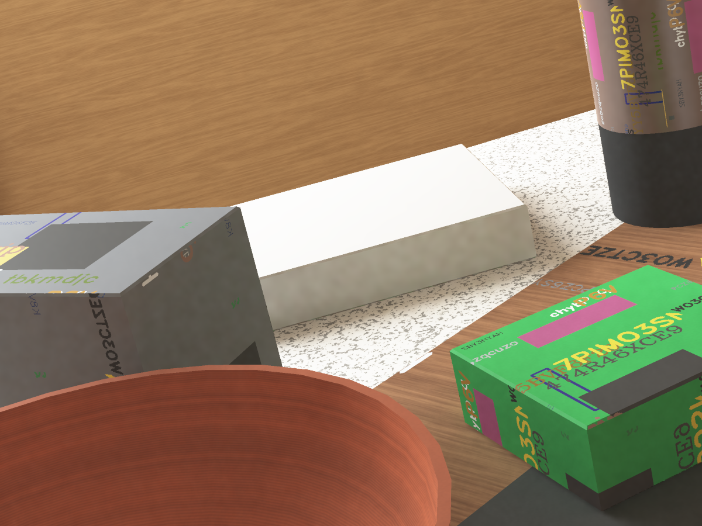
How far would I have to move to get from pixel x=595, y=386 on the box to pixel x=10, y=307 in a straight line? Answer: 17.8 cm
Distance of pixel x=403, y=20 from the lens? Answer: 271.4 cm
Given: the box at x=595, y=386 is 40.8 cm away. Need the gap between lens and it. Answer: 40.8 cm
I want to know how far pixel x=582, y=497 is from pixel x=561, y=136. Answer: 34.5 cm
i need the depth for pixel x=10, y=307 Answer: 44.4 cm
